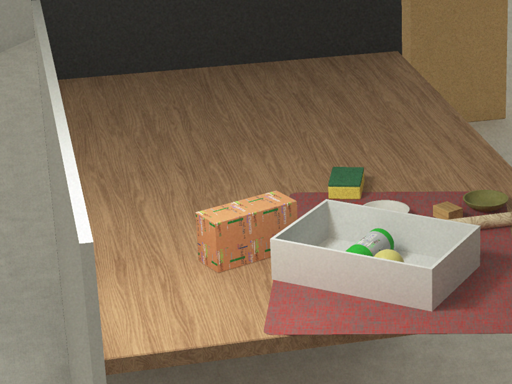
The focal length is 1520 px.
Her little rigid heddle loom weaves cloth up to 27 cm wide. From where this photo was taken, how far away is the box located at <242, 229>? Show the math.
Real span: about 18.0 cm
Endpoints: (198, 244), (296, 218)
Span in the image = sqrt((296 - 198)^2 + (244 - 218)^2) = 101 px
Distance from the camera = focal length * real span / span in the image = 1520 * 18.0 / 101 = 270.9 cm
